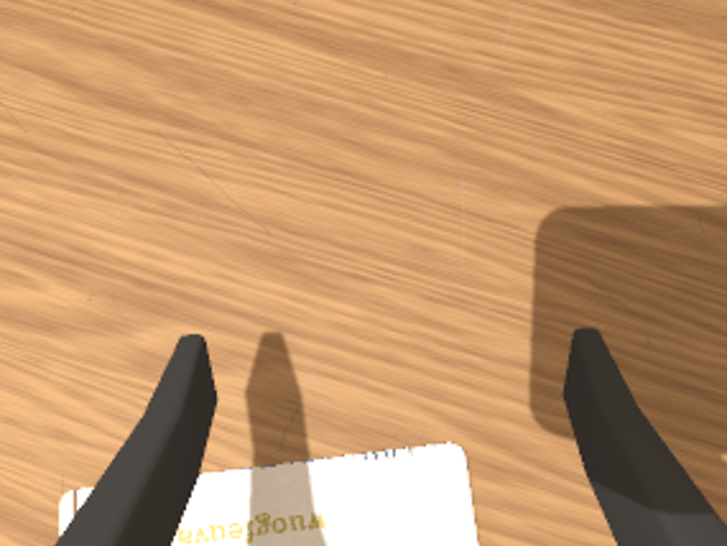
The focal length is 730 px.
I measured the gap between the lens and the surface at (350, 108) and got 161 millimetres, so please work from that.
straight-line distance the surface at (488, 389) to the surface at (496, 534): 28 millimetres
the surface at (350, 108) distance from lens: 161 millimetres
